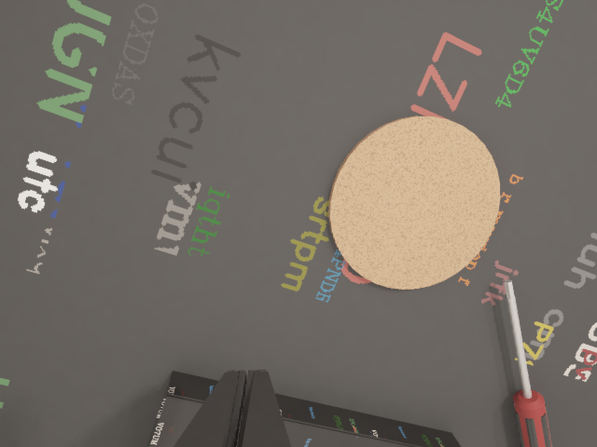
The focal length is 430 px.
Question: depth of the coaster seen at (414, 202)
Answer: 9.2 inches

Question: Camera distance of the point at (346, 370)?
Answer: 10.3 inches

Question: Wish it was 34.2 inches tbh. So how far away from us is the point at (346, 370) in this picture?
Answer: 10.3 inches

